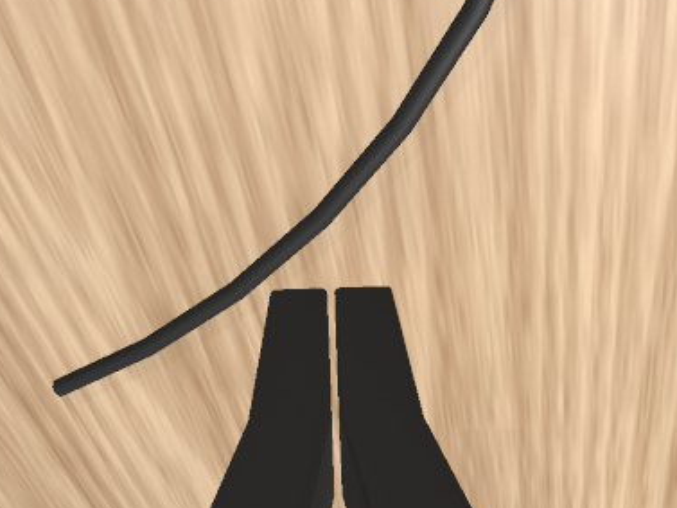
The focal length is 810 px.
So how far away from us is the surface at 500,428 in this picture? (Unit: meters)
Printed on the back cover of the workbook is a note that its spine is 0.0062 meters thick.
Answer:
0.22 meters
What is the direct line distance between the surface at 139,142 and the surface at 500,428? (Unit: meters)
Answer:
0.12 meters
